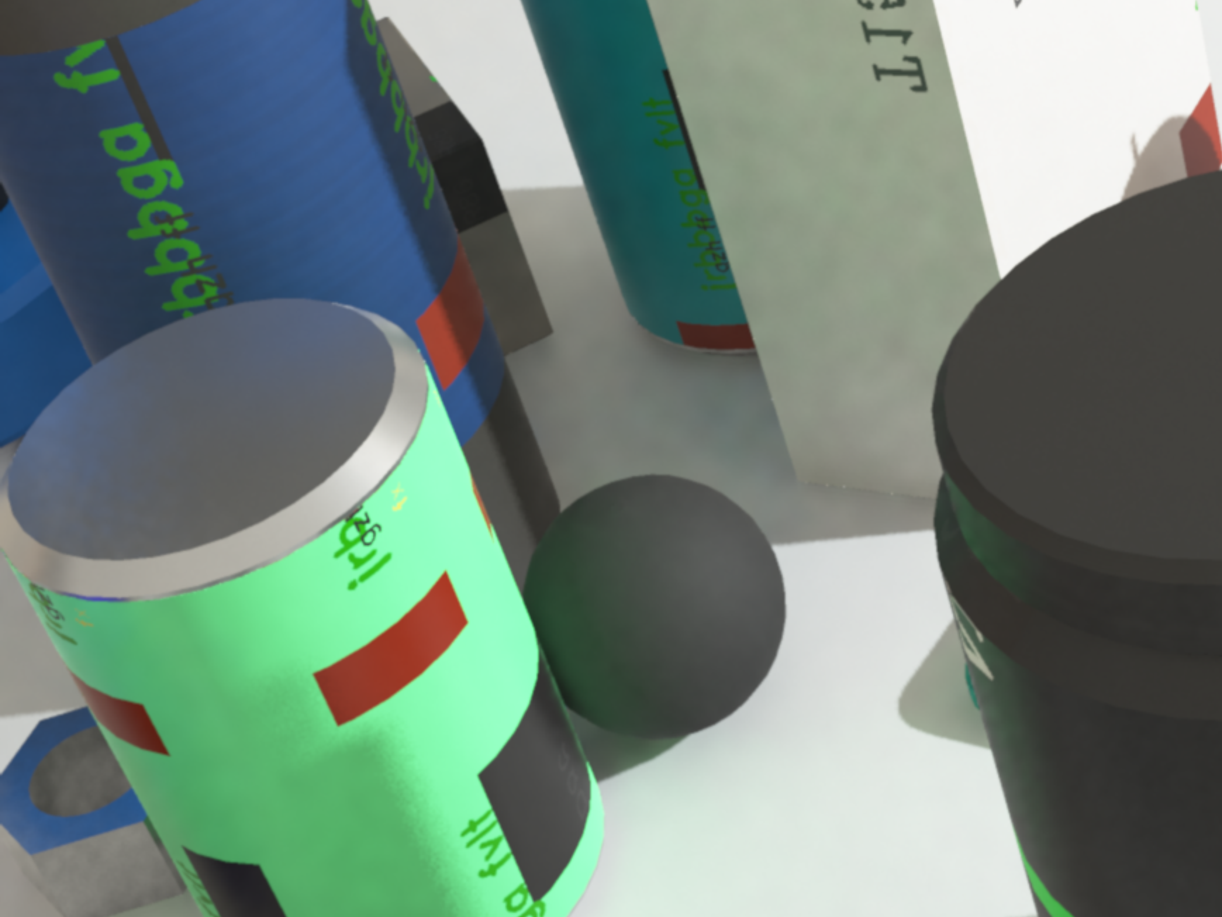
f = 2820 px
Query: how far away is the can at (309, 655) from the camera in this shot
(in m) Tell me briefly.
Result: 0.44 m or so.
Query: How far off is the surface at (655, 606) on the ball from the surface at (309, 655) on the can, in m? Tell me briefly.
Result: I'd say 0.081 m.
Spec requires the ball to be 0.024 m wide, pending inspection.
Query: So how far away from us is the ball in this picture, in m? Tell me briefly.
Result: Approximately 0.5 m.
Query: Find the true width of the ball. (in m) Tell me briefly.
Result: The ball: about 0.046 m.
